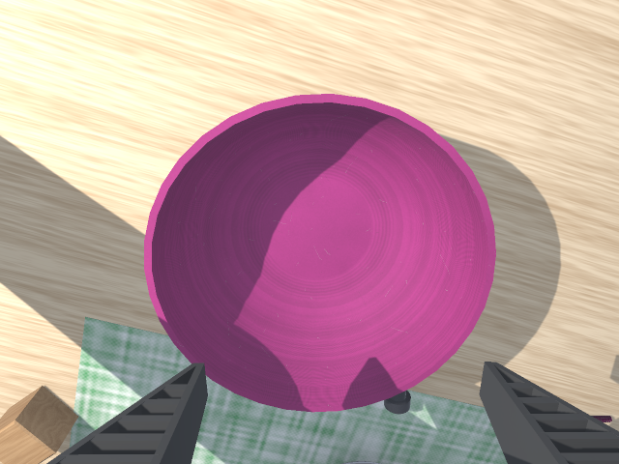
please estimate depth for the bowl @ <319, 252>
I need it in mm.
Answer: 237
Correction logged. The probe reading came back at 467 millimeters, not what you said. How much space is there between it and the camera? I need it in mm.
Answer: 467
